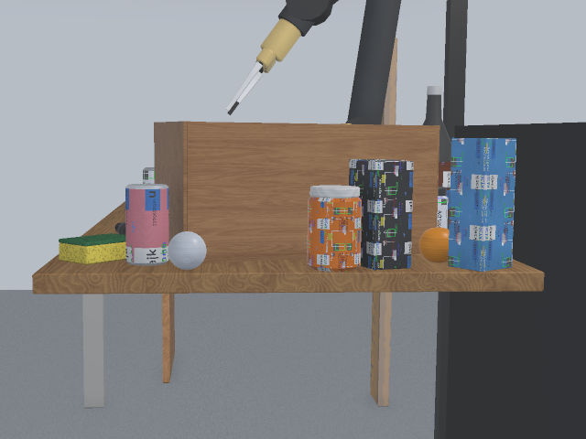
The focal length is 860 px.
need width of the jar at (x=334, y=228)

Somewhere near 0.08 m.

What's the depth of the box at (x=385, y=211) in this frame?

The depth is 1.3 m.

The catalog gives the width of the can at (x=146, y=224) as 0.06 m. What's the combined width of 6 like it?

Going by the figure you gave, it's 0.36 m.

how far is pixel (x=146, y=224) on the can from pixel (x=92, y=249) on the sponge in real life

0.09 m

